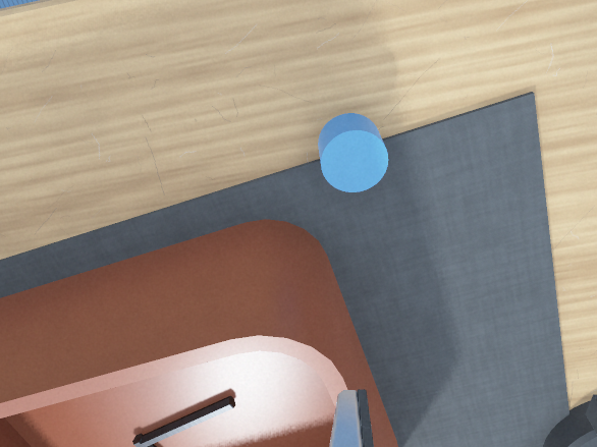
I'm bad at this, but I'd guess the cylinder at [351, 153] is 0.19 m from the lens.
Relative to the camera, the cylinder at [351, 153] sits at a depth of 0.23 m.
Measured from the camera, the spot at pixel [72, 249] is 0.28 m away.
